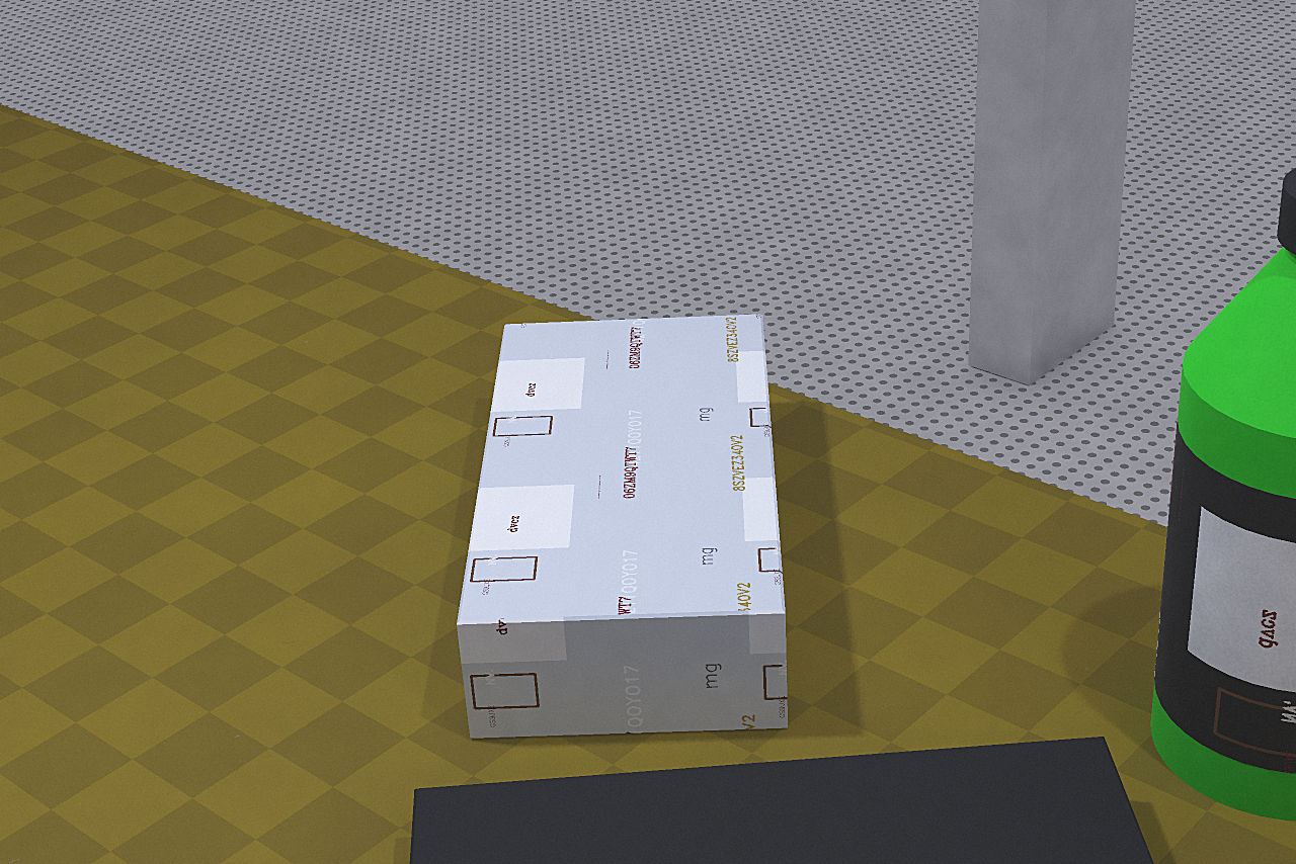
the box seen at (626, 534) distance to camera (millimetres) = 572
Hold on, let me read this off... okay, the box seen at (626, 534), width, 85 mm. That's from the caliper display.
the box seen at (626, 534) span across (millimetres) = 85
